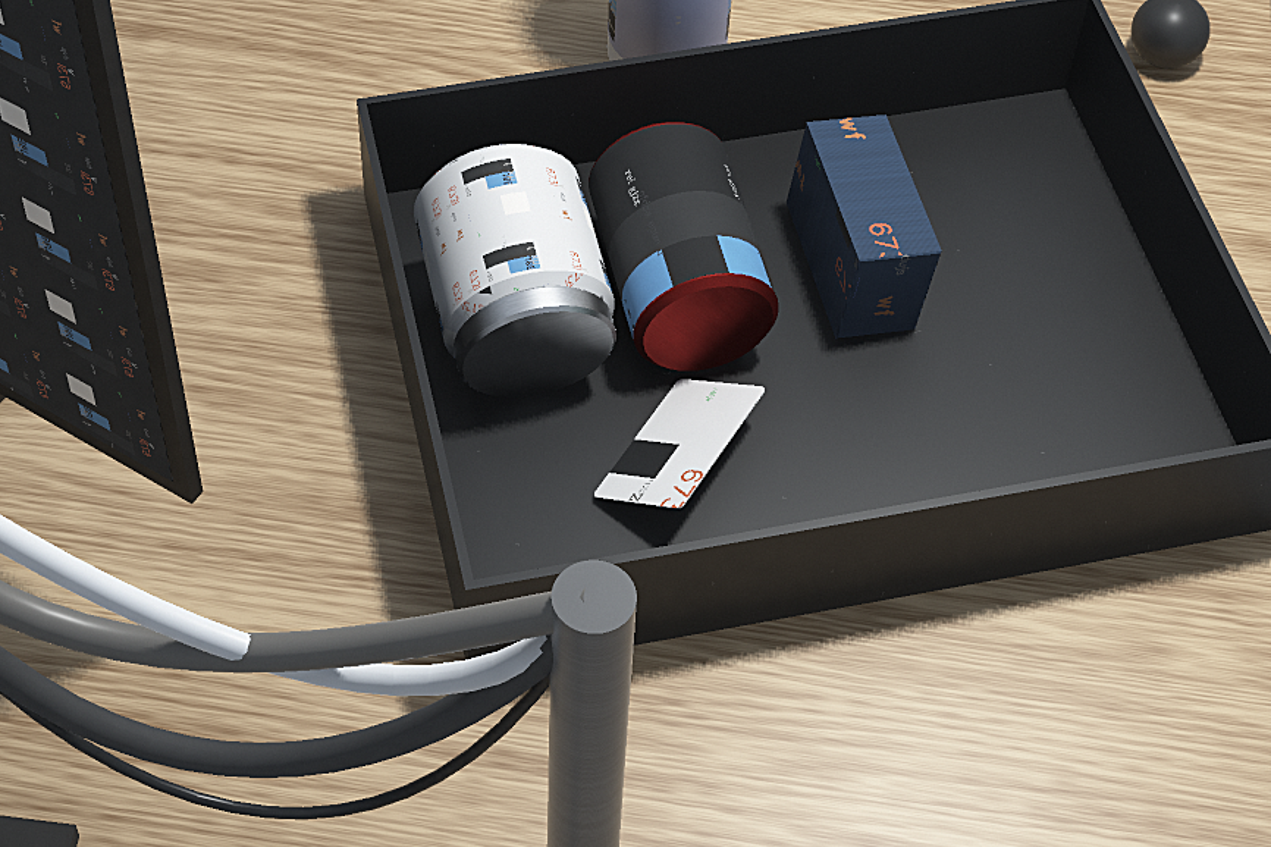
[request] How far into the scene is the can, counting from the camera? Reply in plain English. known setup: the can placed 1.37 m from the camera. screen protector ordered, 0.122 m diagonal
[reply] The depth is 1.37 m.
